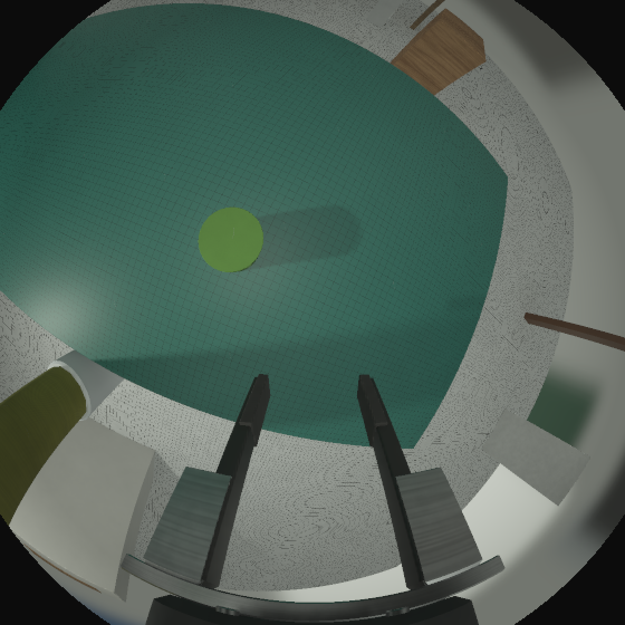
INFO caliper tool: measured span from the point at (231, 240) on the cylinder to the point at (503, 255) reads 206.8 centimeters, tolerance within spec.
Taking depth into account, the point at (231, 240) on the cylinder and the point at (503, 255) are 206.8 centimeters apart.
